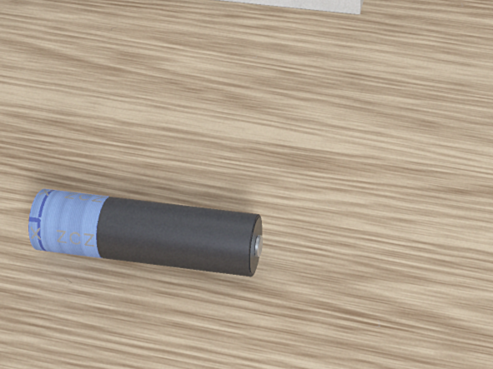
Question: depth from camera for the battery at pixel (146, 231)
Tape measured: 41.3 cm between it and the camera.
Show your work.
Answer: Depth ≈ 41.3 cm (your figure)
So the depth is 41.3 cm.
